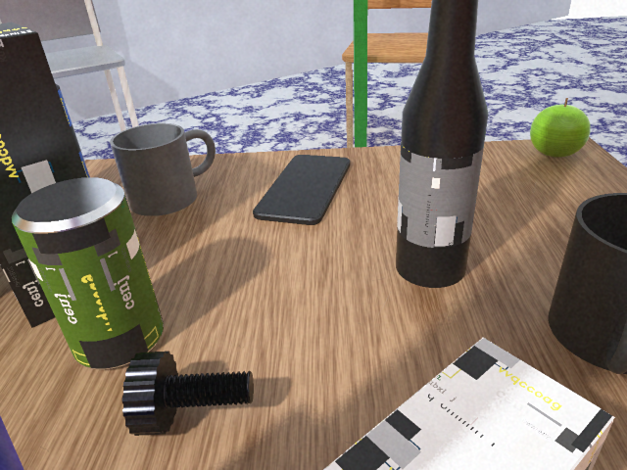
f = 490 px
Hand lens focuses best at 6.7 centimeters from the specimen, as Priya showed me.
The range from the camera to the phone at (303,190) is 54.1 centimeters.
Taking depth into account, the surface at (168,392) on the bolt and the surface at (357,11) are 161.6 centimeters apart.
